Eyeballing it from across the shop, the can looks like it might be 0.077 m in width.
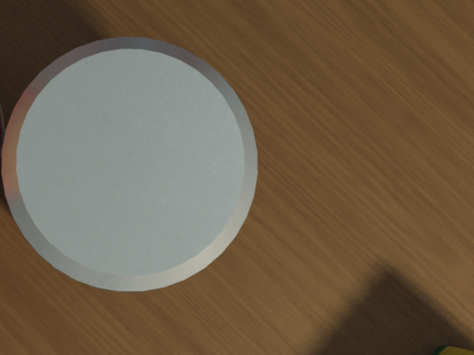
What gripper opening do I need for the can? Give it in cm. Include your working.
Distance ~ 27.8 cm
Opposite edges: (1, 164), (257, 164)
Span in the image = 257 - 1 = 256 px
Focal length ~ 1090 px
Physical span = distance * span in the image / focal length = 27.8 * 256 / 1090 = 6.5 cm
